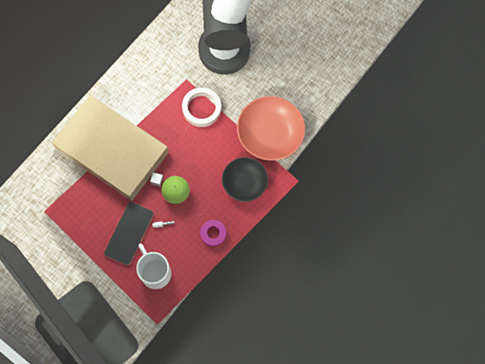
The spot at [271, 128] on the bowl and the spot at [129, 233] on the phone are 0.46 m apart.
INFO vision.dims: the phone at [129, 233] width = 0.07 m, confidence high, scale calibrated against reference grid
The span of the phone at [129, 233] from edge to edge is 0.07 m.
